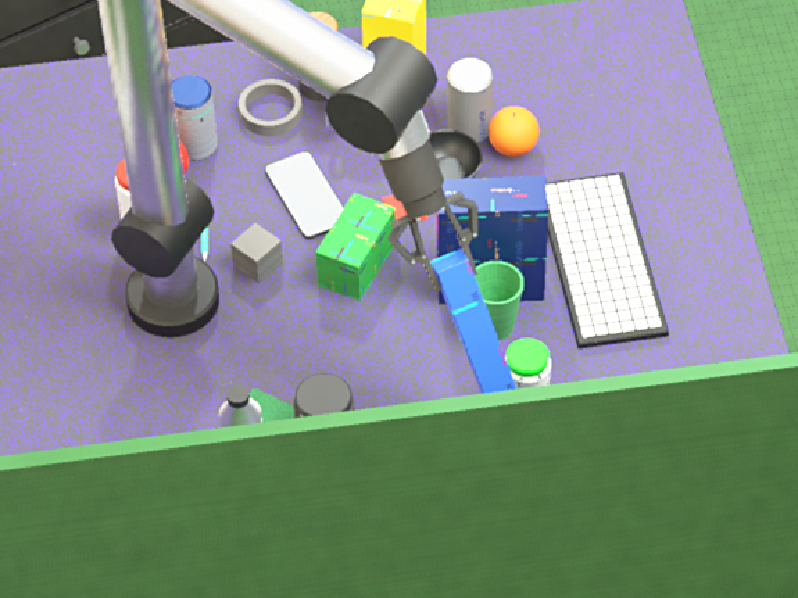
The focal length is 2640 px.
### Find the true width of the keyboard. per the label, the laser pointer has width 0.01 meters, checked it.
0.13 meters

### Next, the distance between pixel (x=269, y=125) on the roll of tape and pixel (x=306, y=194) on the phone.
0.14 meters

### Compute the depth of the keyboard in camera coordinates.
3.78 meters

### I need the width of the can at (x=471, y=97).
0.06 meters

